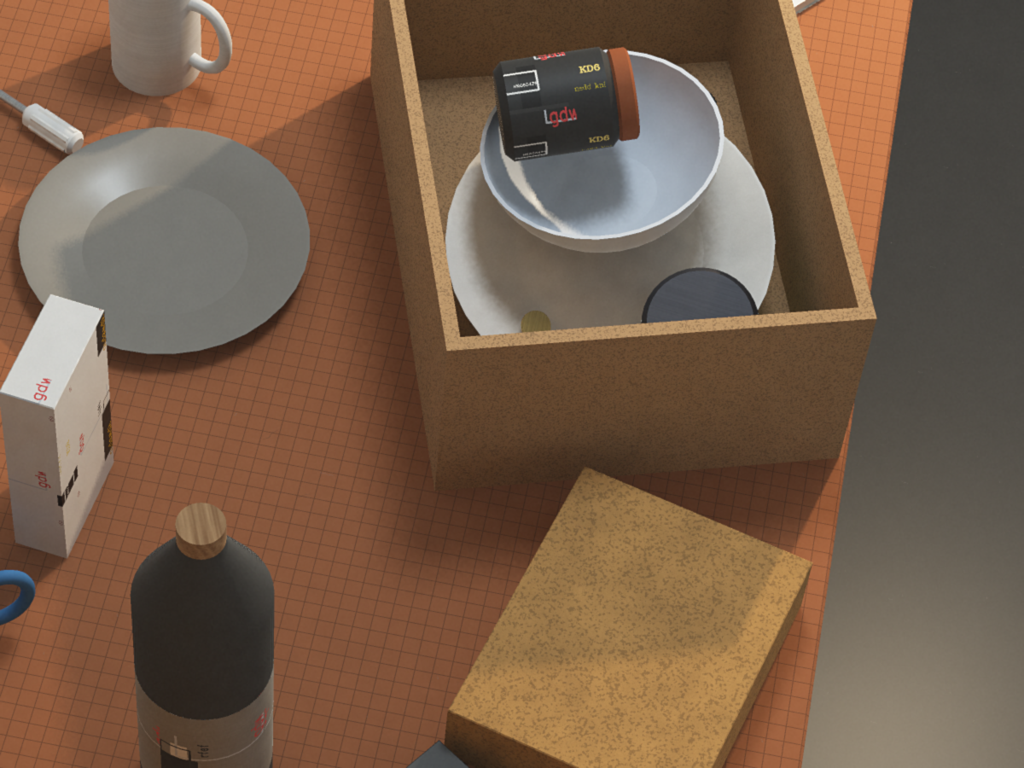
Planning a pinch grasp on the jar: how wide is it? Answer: roughly 0.1 m
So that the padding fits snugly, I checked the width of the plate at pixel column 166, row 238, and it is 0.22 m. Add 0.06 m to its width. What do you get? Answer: 0.28 m
